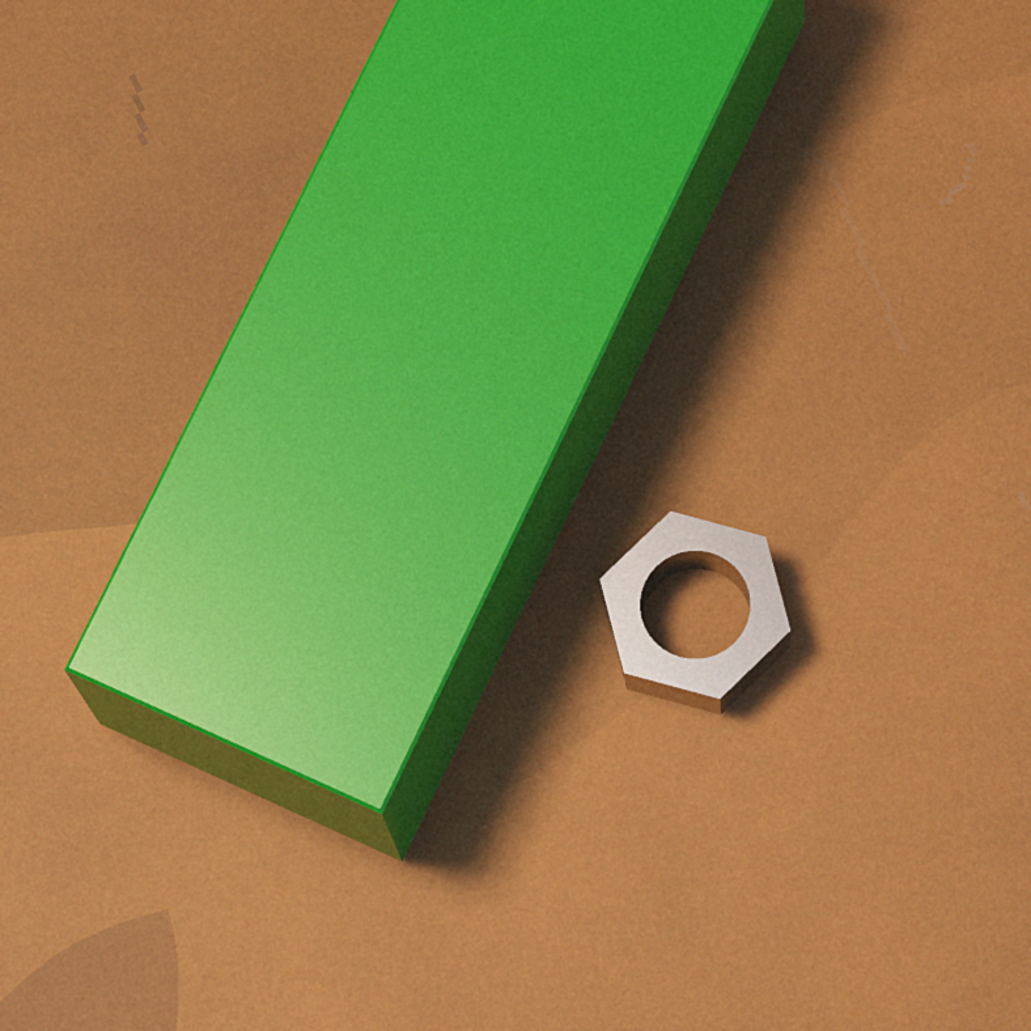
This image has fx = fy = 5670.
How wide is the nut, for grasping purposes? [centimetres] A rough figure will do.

2cm

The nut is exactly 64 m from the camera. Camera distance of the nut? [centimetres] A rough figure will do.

It looks closer to 64cm, so I'd double-check that 64 m.

